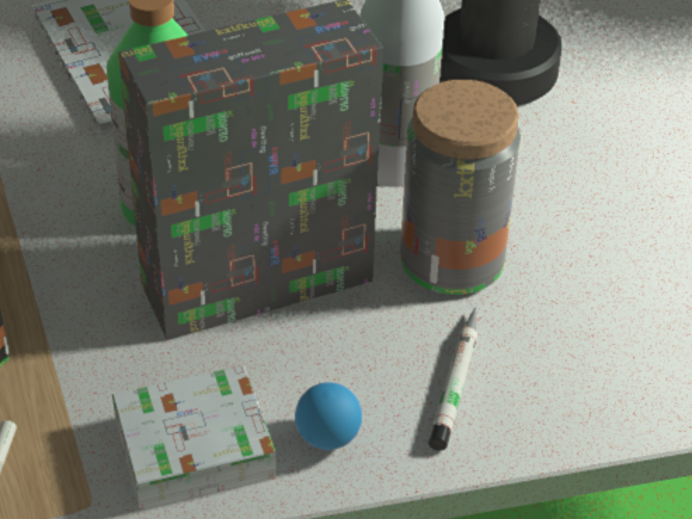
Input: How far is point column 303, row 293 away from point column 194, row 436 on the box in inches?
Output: 6.3 in
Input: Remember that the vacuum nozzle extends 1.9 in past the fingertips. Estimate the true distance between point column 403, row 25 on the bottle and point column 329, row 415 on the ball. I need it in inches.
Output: 11.3 in
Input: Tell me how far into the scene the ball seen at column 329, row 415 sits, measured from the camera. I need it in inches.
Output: 37.5 in
